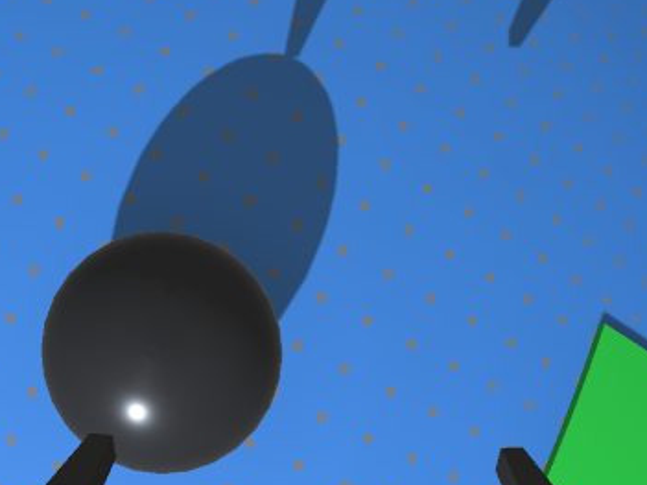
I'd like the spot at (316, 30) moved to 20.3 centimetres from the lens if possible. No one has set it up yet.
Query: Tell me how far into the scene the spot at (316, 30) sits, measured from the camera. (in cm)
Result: roughly 22.1 cm
